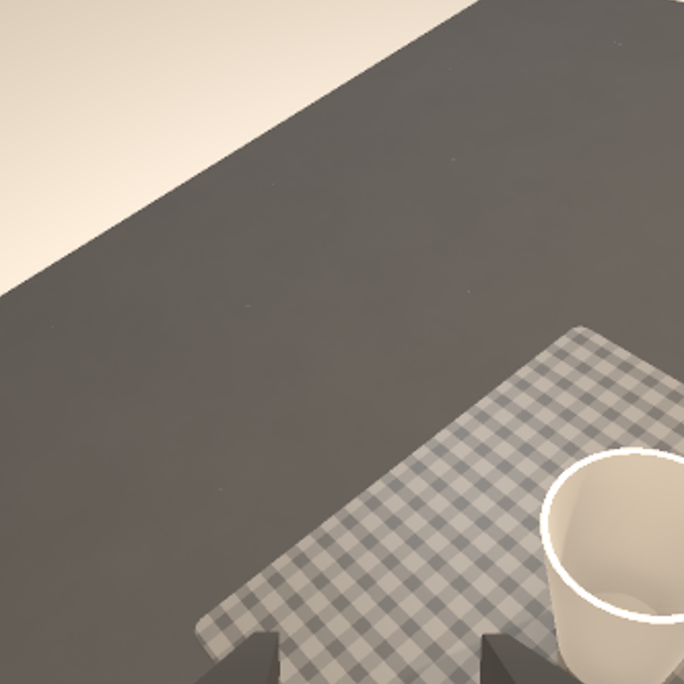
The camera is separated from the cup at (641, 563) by 0.39 metres.
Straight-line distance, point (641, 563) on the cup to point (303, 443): 0.23 metres.
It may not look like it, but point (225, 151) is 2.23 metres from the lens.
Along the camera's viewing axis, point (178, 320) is 0.64 metres out.
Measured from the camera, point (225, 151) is 2.23 metres away.
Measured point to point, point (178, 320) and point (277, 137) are 0.26 metres apart.
